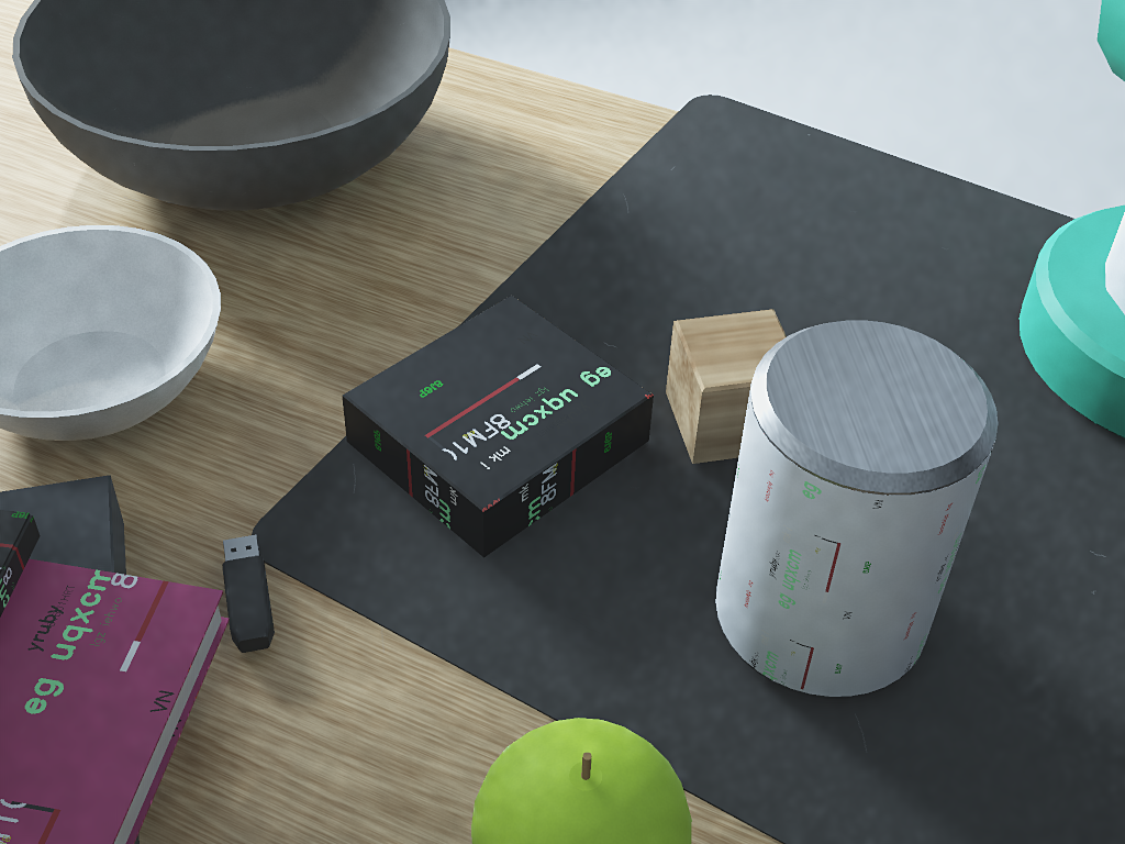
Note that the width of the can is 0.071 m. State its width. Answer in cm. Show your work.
Actual size ≈ 7.1 cm (your figure)
There's nothing to calculate: the width is 7.1 cm.
